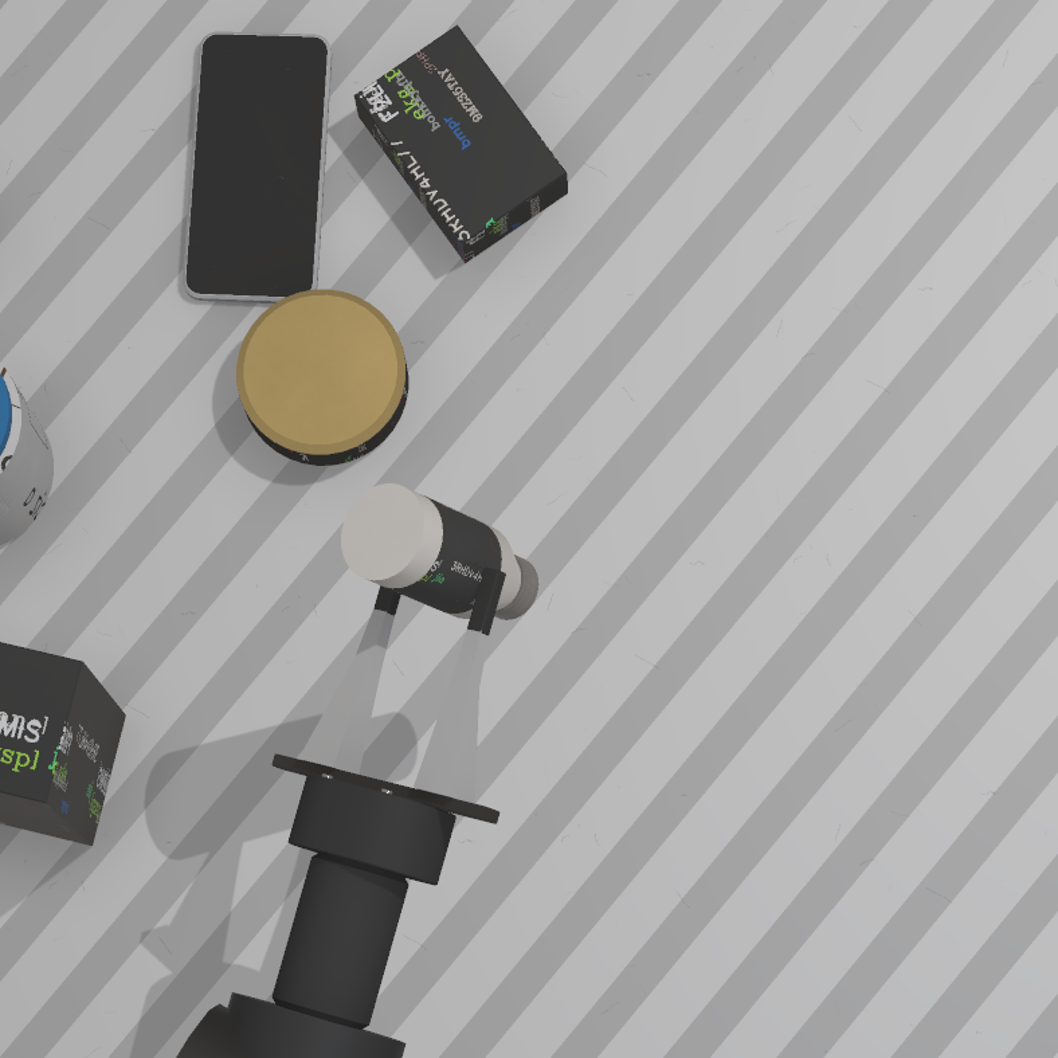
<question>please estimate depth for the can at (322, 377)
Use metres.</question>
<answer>Somewhere near 1.95 m.</answer>
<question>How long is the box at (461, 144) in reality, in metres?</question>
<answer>close to 0.1 m</answer>
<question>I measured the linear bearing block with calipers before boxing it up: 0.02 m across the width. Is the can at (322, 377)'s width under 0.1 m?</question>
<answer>yes</answer>
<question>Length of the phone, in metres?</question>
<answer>About 0.14 m.</answer>
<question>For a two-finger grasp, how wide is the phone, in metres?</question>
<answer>Just about 0.07 m.</answer>
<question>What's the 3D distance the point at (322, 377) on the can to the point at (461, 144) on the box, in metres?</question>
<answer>Around 0.14 m, point to point.</answer>
